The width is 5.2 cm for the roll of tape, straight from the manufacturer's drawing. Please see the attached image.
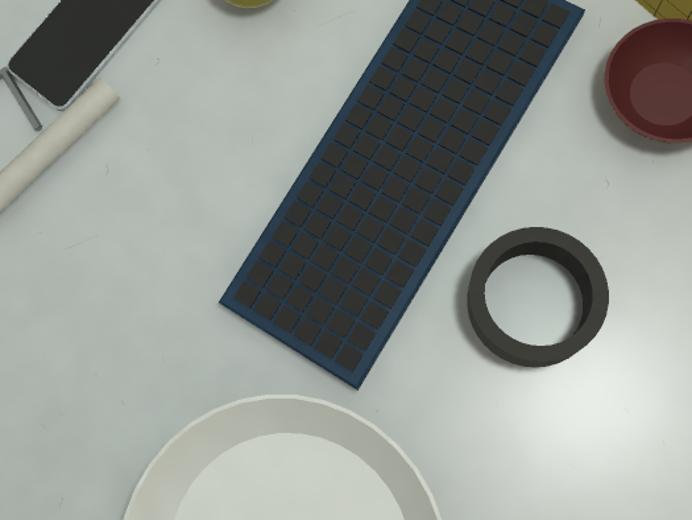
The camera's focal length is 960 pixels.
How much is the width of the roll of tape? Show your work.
Physical size = 5.2 cm (your figure)
No estimate is needed, so the answer is 5.2 cm.
